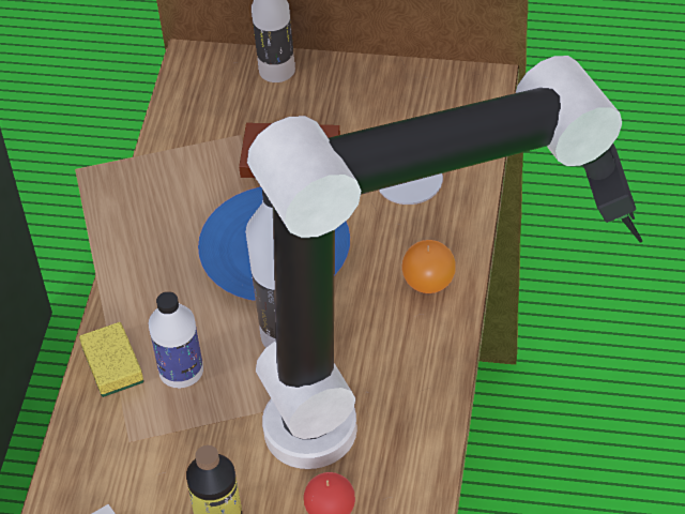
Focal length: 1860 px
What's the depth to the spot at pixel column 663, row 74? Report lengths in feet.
13.7 ft
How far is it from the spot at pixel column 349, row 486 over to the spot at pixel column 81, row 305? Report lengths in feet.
4.8 ft
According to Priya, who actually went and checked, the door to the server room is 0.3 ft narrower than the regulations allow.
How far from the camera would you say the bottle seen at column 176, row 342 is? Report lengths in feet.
8.5 ft
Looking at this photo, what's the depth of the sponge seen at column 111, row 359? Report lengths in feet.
8.8 ft
